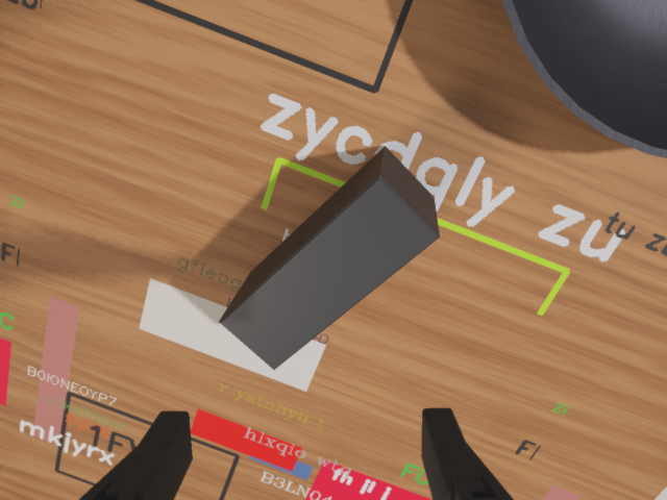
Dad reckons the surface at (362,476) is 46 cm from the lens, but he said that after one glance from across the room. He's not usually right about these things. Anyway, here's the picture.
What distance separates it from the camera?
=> 34.2 cm
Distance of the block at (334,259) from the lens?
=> 21.9 cm
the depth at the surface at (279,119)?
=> 25.4 cm
